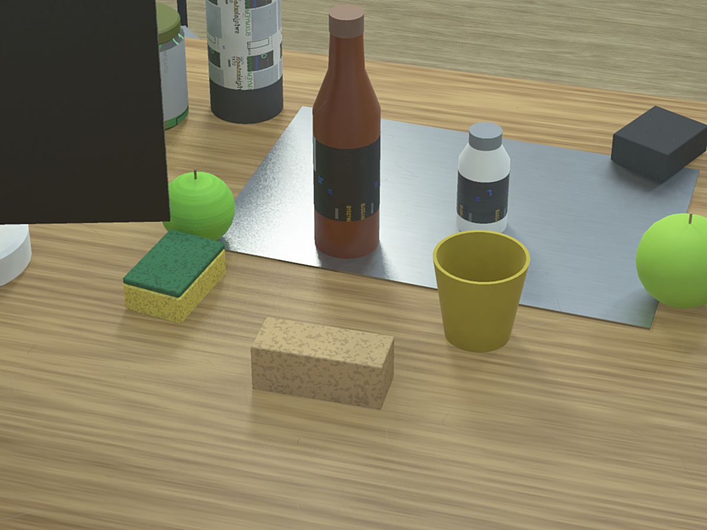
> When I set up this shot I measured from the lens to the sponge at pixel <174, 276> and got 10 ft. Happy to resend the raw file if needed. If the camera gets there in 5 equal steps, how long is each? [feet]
2 ft
